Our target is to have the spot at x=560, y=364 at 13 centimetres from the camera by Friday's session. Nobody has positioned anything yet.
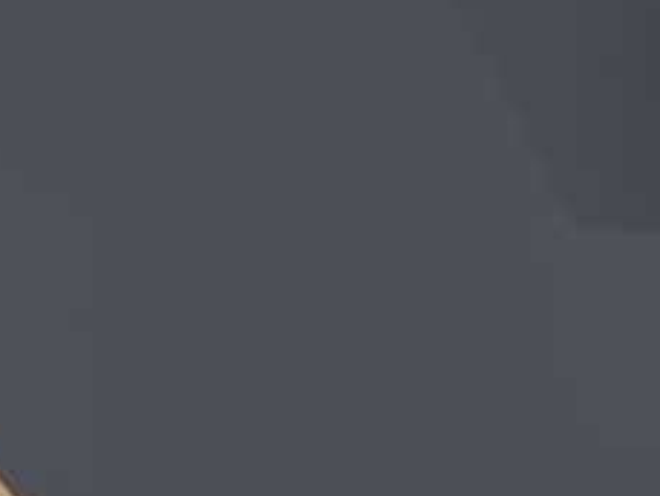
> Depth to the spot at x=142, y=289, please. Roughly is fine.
23 centimetres
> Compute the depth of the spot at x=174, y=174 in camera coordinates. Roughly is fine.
23 centimetres
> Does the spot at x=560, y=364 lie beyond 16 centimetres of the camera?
yes
